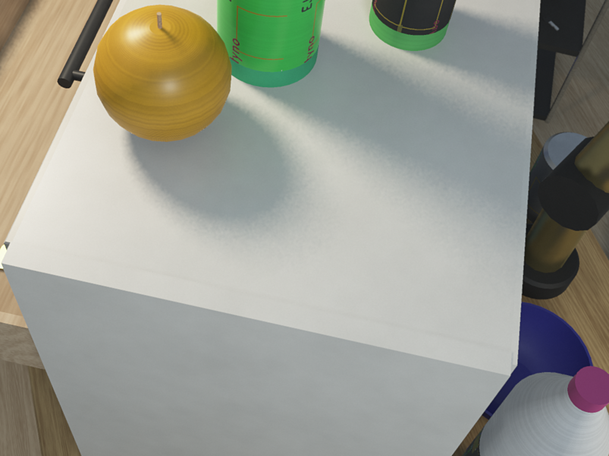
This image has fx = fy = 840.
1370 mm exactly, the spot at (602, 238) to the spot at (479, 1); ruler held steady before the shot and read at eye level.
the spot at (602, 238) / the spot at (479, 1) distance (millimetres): 1370
